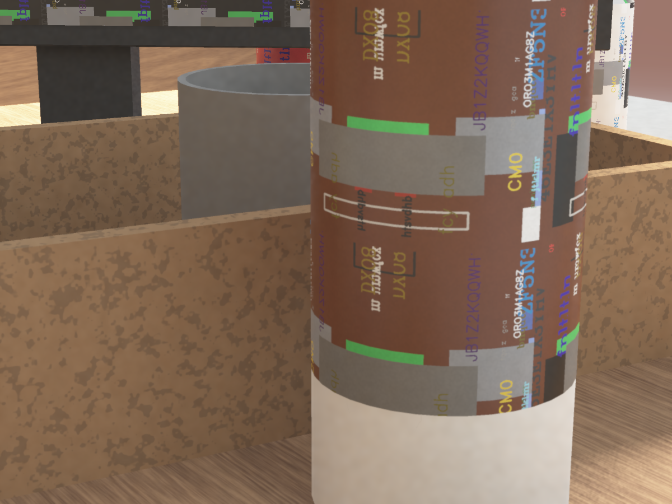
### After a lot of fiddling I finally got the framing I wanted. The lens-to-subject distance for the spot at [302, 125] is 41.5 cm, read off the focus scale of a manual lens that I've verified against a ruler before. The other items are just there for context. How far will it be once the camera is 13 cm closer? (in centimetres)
28.5

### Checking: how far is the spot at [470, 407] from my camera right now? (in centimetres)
31.2

